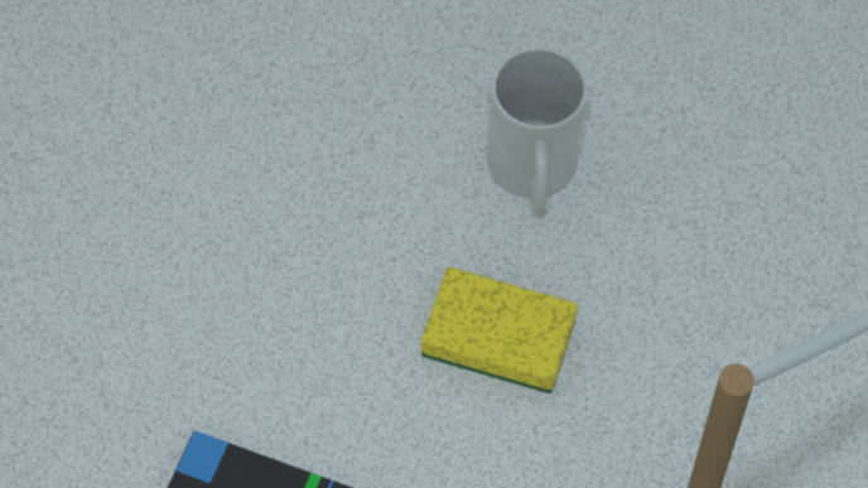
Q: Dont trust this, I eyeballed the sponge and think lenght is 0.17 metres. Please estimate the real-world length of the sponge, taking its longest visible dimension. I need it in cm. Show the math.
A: Distance ≈ 186.8 cm
Opposite edges: (432, 310), (565, 349)
Apparent size = sqrt((565 - 432)^2 + (349 - 310)^2) = 139 px
Focal length ≈ 2470 px
Physical size = distance * apparent size / focal length = 186.8 * 139 / 2470 = 10.5 cm
